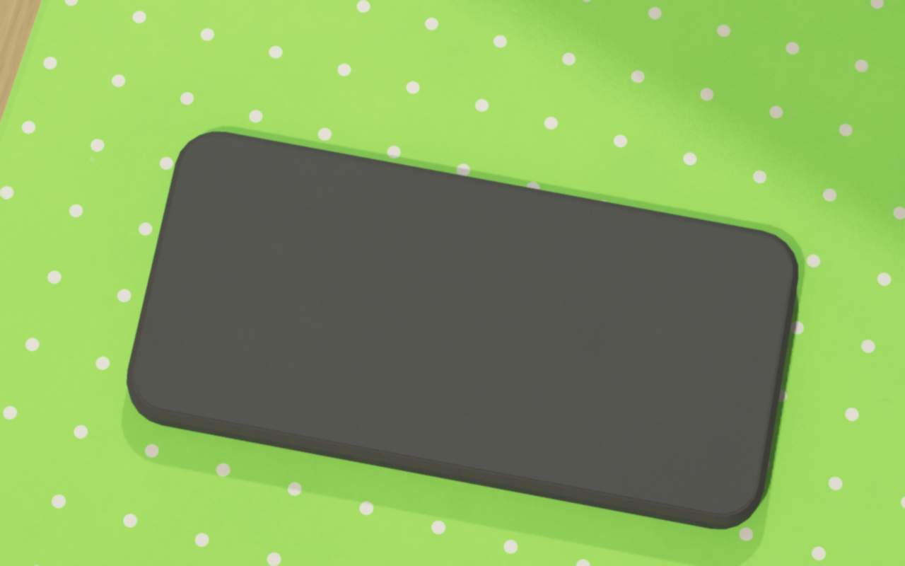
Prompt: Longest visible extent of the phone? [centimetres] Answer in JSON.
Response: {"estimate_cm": 14.3}

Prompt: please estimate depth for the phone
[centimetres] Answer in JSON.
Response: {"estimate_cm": 69.4}

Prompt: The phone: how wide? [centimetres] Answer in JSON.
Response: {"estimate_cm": 7}

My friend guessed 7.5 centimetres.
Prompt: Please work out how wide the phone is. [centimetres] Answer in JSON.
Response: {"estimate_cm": 7}

